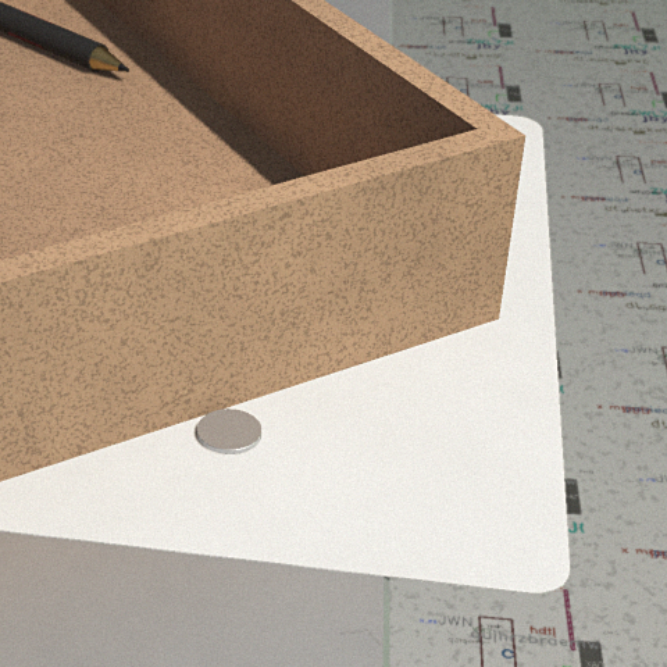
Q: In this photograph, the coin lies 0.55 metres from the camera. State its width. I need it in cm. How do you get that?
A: Depth = 55.0 cm (given)
Edges: (198, 431), (261, 431)
Apparent size = 261 - 198 = 63 px
Focal length ≈ 1500 px
Physical size = depth * apparent size / focal length = 55.0 * 63 / 1500 = 2.3 cm
